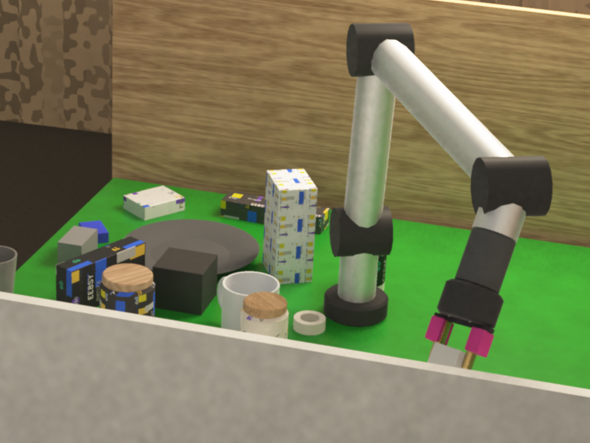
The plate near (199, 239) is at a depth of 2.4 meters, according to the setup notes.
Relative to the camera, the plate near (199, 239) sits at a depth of 2.4 meters.
